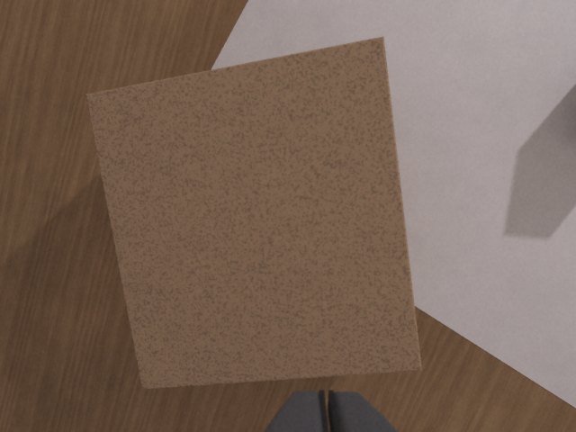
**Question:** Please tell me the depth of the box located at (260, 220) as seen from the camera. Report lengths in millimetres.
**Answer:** 167 millimetres

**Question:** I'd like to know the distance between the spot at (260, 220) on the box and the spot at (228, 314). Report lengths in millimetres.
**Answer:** 49 millimetres

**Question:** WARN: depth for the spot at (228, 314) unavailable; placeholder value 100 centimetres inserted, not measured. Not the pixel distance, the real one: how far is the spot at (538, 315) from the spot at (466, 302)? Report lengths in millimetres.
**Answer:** 44 millimetres

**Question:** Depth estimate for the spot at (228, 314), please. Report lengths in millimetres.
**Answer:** 174 millimetres

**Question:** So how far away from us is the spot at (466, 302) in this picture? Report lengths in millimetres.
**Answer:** 231 millimetres

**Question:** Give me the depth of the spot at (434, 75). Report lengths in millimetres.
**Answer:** 218 millimetres

